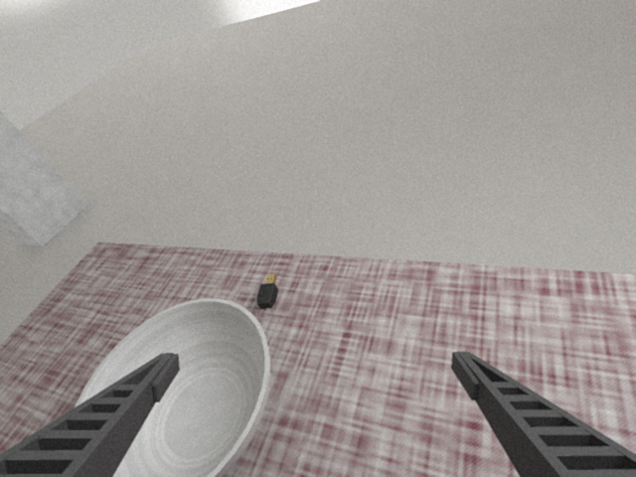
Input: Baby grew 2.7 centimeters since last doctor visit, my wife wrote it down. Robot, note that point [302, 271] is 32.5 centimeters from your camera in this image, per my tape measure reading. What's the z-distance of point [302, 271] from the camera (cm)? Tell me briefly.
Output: Depth: 32.5 centimeters.
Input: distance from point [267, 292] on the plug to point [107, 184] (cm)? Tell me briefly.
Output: It comes to 214.6 centimeters.
